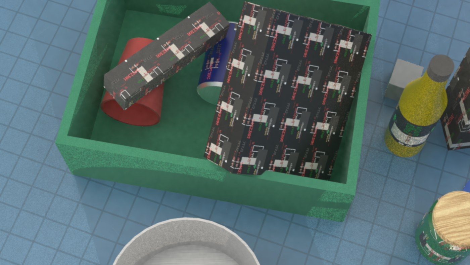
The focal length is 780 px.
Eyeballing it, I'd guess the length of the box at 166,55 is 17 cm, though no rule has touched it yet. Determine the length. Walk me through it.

Distance ~ 109.4 cm
Opposite edges: (110, 94), (221, 14)
Size in the image = sqrt((221 - 110)**2 + (94 - 14)**2) = 137 px
Actual size = distance * size in the image / focal length = 109.4 * 137 / 780 = 19.2 cm
